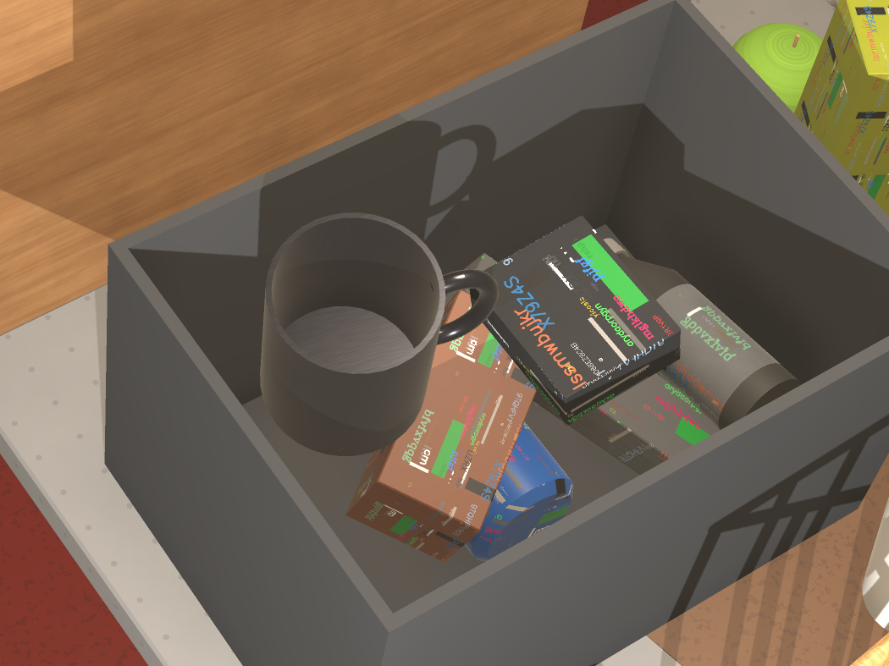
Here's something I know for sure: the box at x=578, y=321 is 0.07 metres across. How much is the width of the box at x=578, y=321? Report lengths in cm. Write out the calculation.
Physical size = 7.0 cm, as given
No estimate is needed, so the answer is 7.0 cm.
